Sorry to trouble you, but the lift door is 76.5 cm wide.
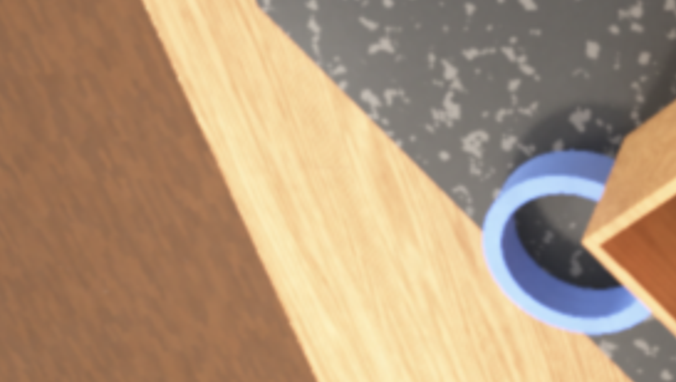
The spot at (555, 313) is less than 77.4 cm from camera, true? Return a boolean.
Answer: True
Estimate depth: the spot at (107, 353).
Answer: About 183.3 cm.
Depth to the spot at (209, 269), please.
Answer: About 160.8 cm.
